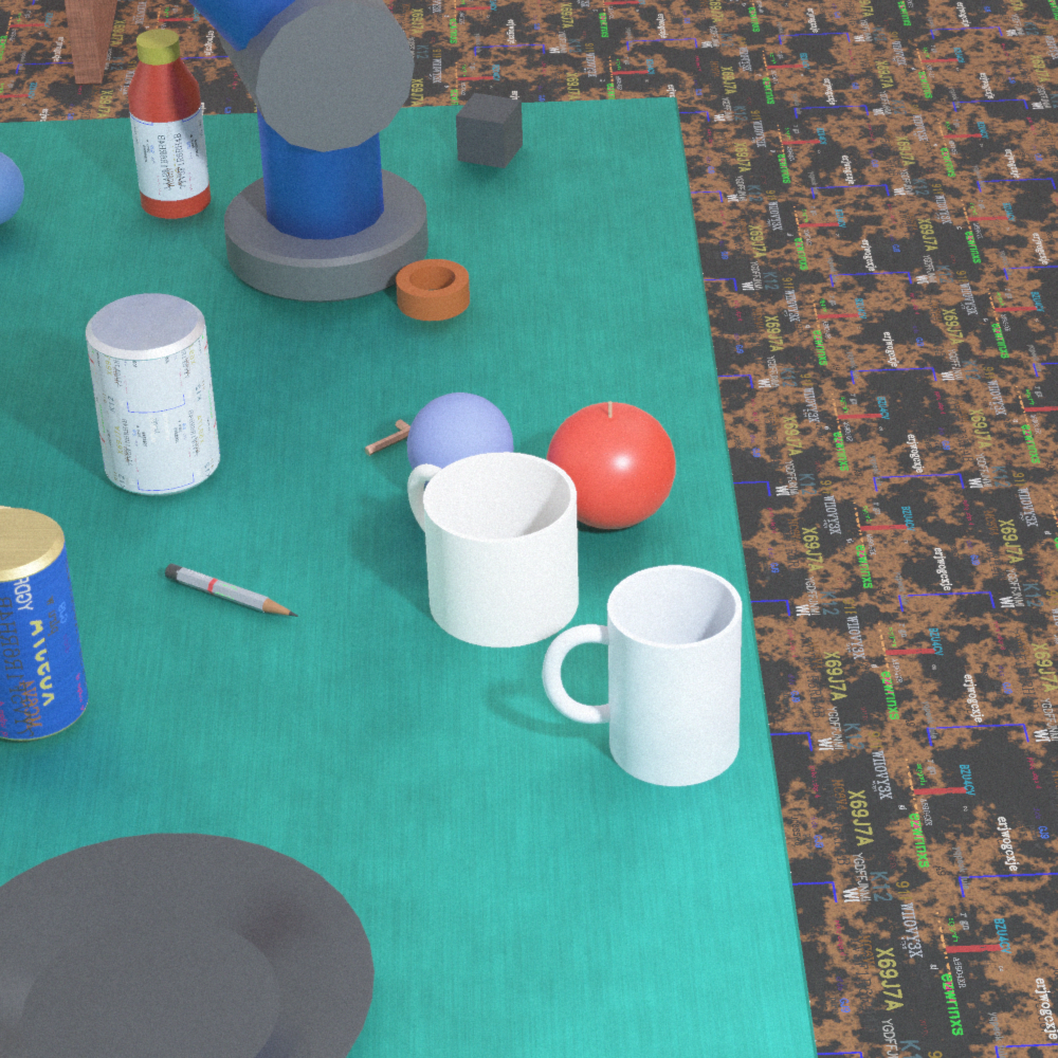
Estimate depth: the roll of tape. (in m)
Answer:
1.98 metres
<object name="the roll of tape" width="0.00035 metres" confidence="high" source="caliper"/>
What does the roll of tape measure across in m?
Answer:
That 0.00035 metres doesn't fit this picture. I'd estimate 0.05 metres.
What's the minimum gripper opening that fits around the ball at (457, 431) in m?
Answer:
0.06 metres
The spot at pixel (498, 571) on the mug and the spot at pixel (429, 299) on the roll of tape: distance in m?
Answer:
0.36 metres
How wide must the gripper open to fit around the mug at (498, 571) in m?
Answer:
0.09 metres
